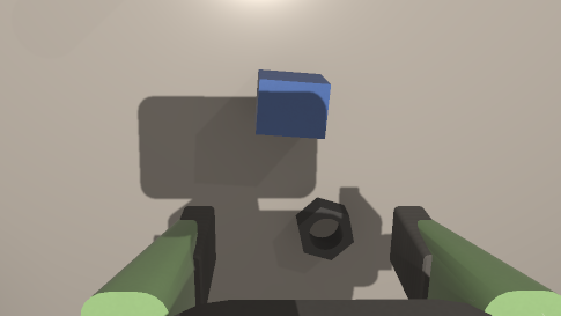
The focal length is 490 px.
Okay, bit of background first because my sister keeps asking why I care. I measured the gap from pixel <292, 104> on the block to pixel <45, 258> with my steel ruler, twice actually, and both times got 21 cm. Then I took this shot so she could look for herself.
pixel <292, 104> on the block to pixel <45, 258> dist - 21 cm
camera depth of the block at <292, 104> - 28 cm
